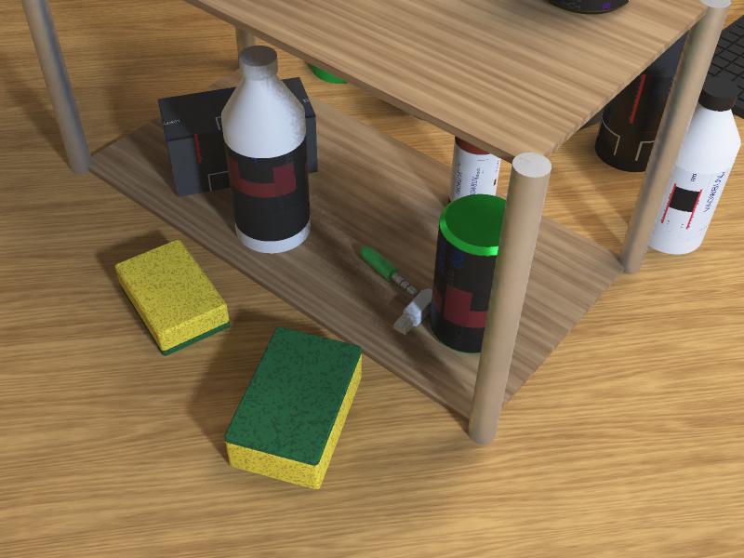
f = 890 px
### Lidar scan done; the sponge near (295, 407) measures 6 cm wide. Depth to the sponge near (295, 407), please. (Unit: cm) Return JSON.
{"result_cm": 50.9}

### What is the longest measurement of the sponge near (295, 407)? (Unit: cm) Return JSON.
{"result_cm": 8.9}

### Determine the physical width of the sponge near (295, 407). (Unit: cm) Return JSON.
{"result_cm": 6}

